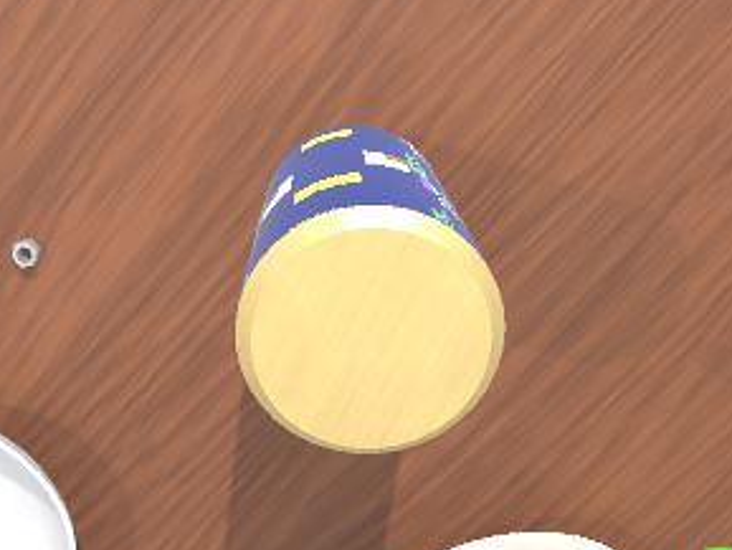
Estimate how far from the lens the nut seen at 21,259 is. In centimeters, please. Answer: 30.7 cm
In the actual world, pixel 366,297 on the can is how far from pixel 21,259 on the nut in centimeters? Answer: 17.8 cm
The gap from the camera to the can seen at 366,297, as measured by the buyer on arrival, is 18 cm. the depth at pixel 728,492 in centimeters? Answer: 34.3 cm
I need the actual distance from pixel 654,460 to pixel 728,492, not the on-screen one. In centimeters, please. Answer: 4.6 cm
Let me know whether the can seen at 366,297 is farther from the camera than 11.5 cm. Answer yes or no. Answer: Yes
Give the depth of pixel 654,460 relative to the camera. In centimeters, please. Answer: 33.4 cm
